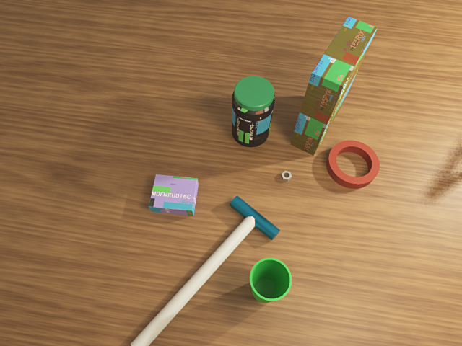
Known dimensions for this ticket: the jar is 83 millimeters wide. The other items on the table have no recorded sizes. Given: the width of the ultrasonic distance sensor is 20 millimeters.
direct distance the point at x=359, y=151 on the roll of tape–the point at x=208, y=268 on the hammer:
429 millimeters
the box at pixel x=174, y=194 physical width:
94 millimeters
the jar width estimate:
83 millimeters
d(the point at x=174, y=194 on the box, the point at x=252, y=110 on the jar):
235 millimeters
